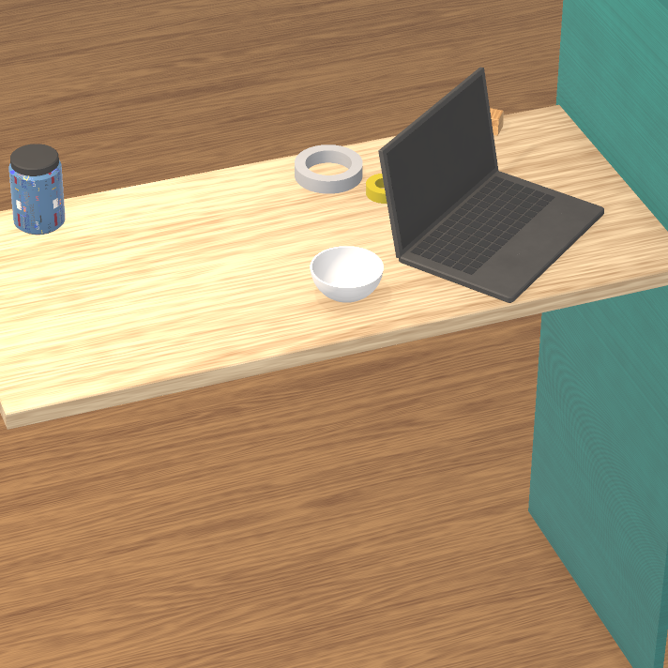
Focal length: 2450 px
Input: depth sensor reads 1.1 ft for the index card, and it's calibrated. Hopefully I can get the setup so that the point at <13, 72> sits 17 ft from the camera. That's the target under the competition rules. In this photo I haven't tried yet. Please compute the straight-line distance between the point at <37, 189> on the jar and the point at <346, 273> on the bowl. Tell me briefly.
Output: ~1.6 ft
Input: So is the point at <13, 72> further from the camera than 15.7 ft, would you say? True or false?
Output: True.
